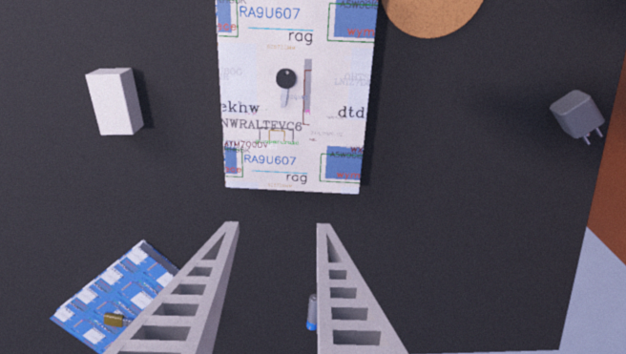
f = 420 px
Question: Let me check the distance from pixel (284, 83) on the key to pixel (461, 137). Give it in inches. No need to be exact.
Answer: roughly 8 inches

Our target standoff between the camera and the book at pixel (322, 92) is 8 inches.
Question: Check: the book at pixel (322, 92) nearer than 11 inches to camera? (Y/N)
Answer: N

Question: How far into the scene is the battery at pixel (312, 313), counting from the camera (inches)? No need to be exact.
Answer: It's 21 inches away.

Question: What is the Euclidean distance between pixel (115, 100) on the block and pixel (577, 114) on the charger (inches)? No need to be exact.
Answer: roughly 17 inches

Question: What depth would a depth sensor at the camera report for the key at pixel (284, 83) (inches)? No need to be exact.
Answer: About 15 inches from the camera.

